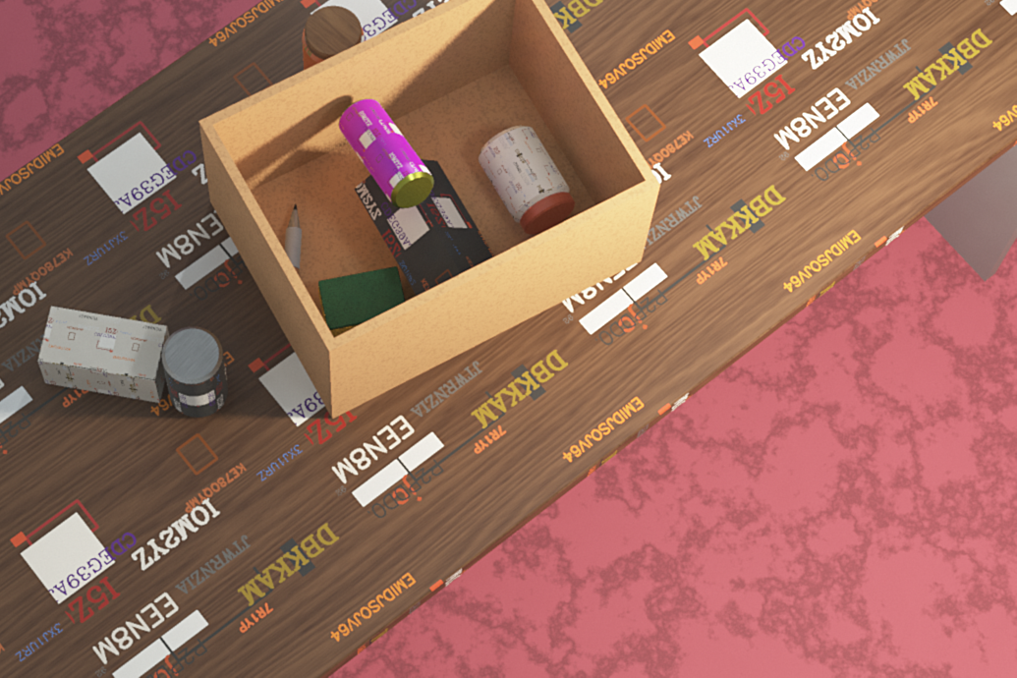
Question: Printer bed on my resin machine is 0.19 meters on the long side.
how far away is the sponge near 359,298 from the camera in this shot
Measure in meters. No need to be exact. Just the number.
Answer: 3

